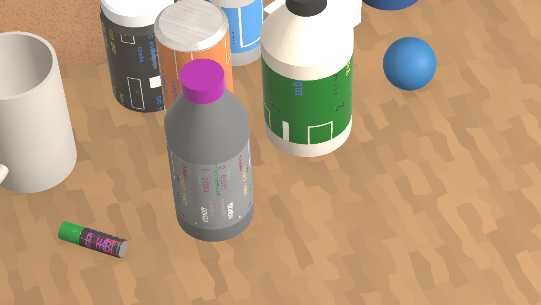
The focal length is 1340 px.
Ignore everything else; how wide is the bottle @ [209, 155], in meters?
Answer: around 0.057 m
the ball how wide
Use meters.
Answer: around 0.042 m
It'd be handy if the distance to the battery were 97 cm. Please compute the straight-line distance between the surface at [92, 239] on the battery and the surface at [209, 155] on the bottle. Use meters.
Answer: around 0.124 m
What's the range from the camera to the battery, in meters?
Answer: around 0.98 m
